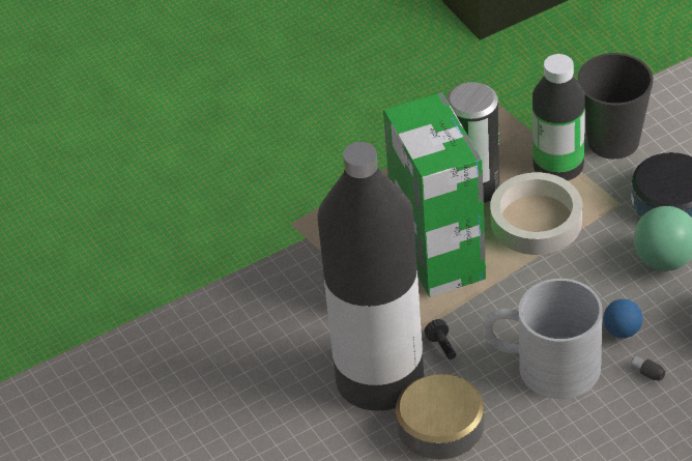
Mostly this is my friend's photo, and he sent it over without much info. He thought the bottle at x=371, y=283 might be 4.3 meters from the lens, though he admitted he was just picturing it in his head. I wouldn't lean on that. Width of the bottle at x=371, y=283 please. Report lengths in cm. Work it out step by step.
Distance ≈ 218.8 cm
Opposite edges: (324, 280), (416, 272)
Size in the image = √((416 − 324)² + (280 − 272)²) = 92 px
Focal length ≈ 2350 px
Real size = distance × size in the image ÷ focal length = 218.8 × 92 ÷ 2350 = 8.6 cm
